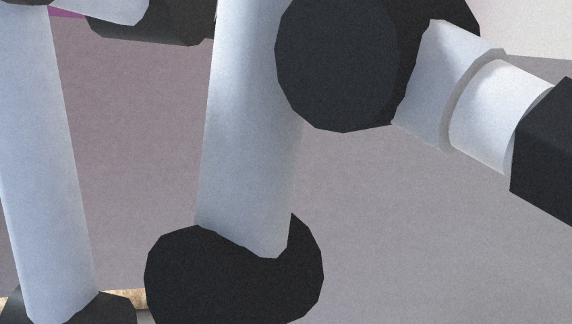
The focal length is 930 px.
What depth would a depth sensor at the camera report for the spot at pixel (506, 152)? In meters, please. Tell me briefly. Close to 0.494 m.
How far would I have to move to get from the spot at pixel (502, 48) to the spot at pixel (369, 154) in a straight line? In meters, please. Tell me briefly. roughly 1.603 m
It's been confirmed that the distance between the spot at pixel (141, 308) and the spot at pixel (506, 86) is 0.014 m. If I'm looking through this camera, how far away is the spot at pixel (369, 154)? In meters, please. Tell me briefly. Its depth is about 2.125 m.
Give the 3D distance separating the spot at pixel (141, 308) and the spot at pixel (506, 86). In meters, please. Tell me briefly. 0.014 m can't be right. It looks like about 0.714 m.
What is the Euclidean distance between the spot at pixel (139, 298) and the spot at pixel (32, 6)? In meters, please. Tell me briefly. Around 0.566 m, point to point.
